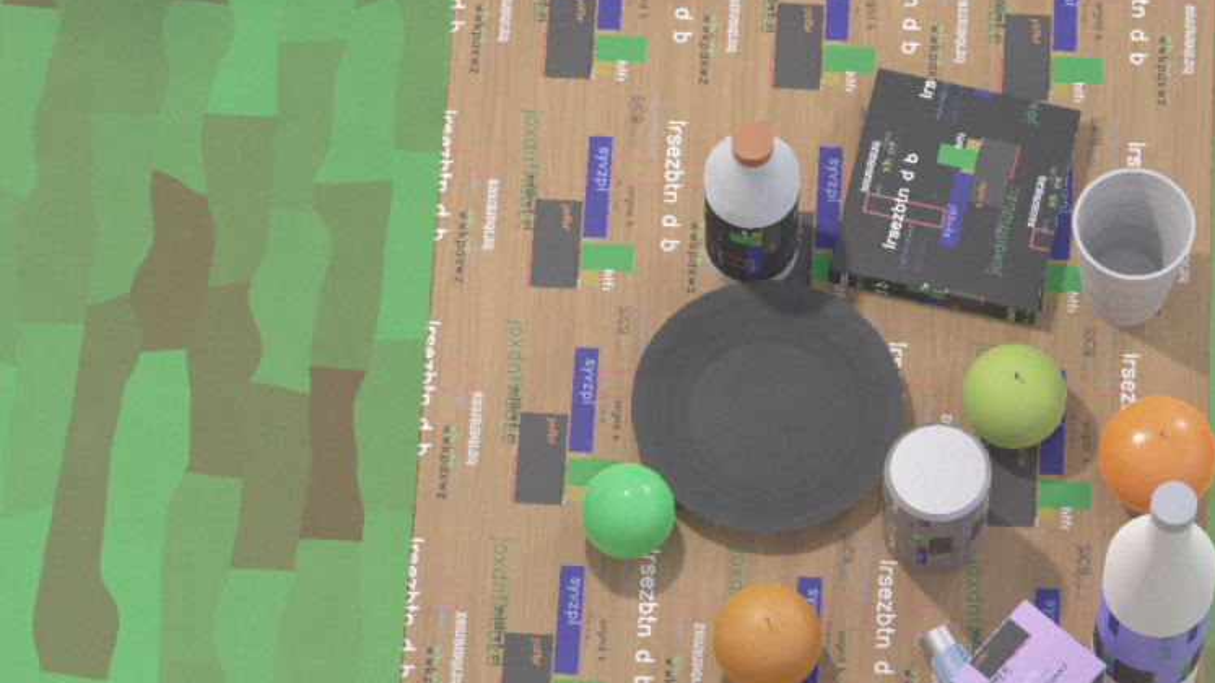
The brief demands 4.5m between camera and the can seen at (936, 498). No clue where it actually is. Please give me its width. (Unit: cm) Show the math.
Depth ≈ 399.2 cm
Opposite edges: (884, 494), (987, 502)
Size in the image = √((987 − 884)² + (502 − 494)²) = 103 px
Focal length ≈ 5790 px
True size = depth × size in the image / focal length = 399.2 × 103 / 5790 = 7.1 cm
